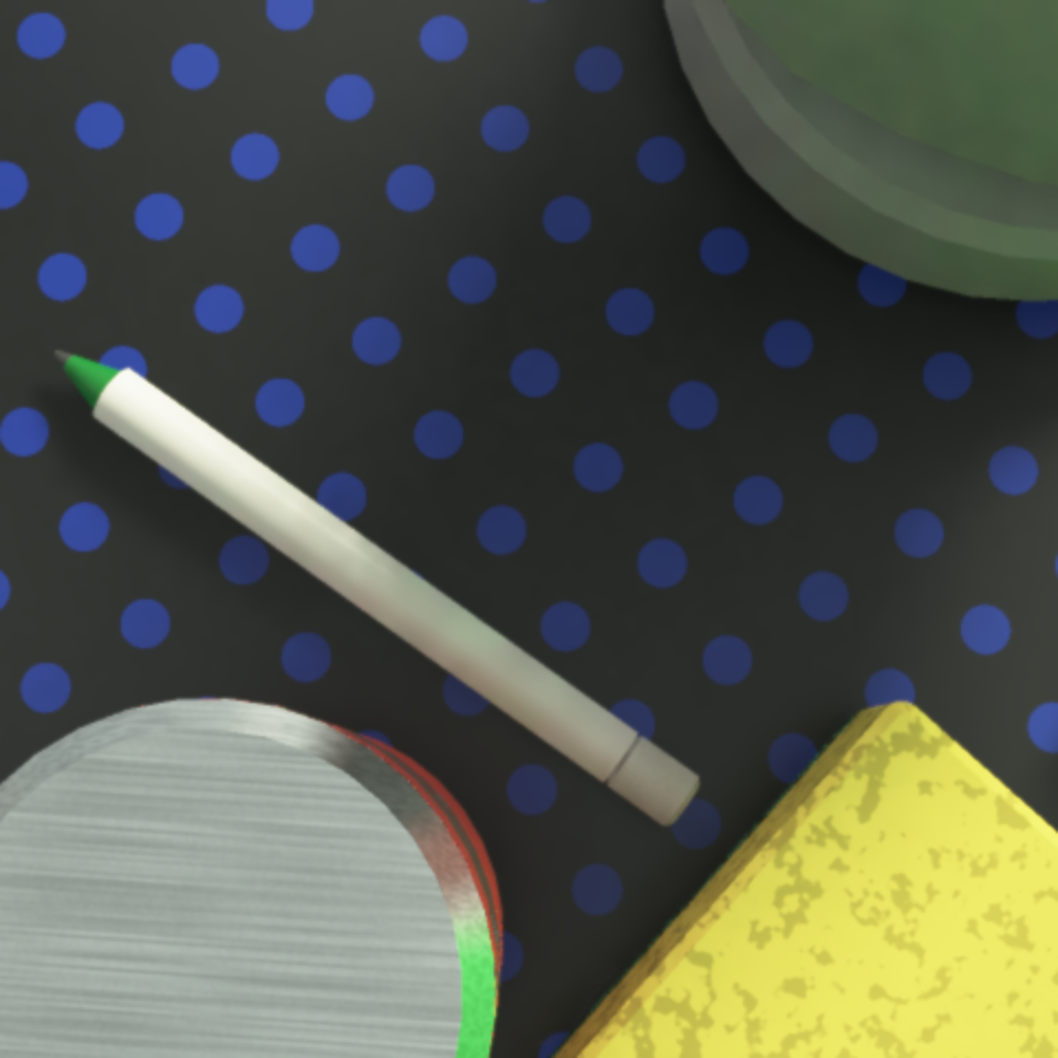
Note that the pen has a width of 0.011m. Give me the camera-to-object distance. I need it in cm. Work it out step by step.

Real size = 1.1 cm, as given
Opposite edges: (353, 603), (387, 555)
Size in pixels = sqrt((387 - 353)^2 + (603 - 555)^2) = 59 px
Focal length ≈ 1910 px
Distance = focal length * real size / size in pixels = 1910 * 1.1 / 59 = 35.6 cm
